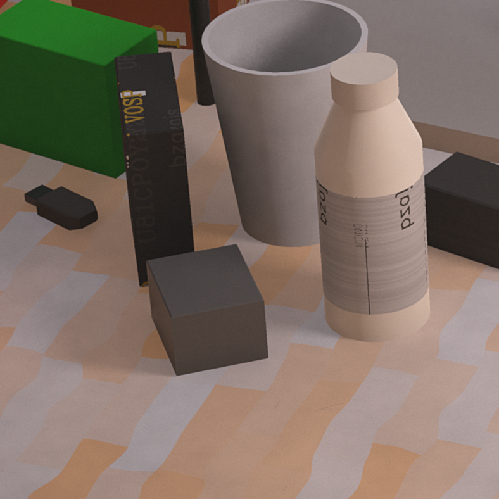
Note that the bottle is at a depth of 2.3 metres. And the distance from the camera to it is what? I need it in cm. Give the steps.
Distance from the camera = 230.0 cm (your figure)
So the depth is 230.0 cm.
